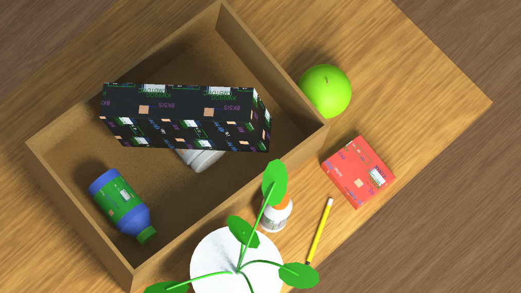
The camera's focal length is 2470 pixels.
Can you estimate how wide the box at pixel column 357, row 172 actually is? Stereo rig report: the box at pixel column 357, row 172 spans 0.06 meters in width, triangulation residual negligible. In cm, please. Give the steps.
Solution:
Actual size ≈ 6.0 cm, as given
No estimate is needed, so the answer is 6.0 cm.
